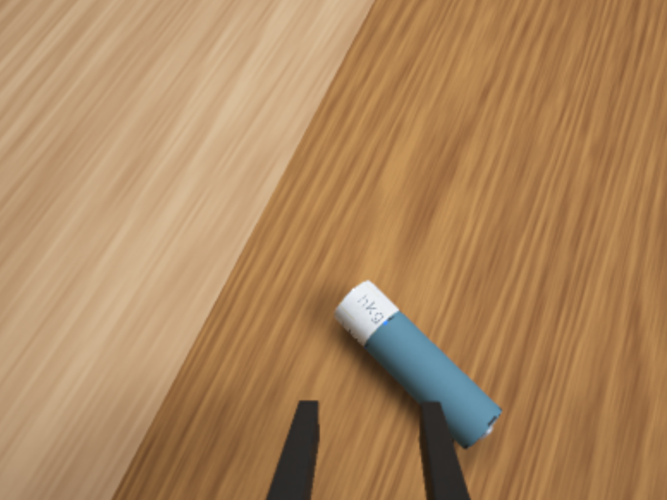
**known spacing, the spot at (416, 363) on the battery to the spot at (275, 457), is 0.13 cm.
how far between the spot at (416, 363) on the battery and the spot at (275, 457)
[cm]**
0.13 cm can't be right. It looks like about 4.6 cm.

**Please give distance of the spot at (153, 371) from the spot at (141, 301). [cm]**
2.2 cm

